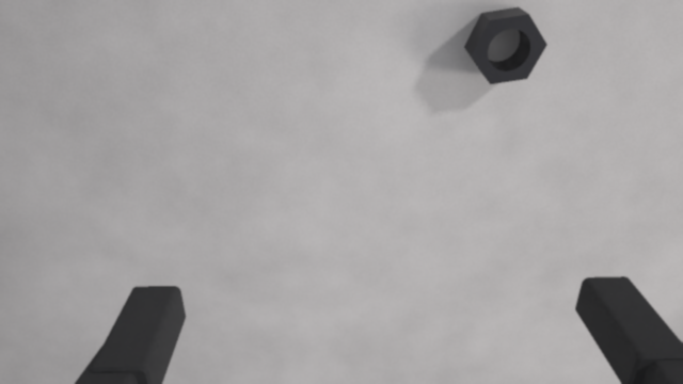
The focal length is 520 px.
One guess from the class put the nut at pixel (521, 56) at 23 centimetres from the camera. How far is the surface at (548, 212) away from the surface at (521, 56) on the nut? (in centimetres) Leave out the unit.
9

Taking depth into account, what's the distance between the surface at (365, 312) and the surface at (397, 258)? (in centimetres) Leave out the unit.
4

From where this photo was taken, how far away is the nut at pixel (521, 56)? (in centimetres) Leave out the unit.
21

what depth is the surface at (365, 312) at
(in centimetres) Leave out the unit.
29

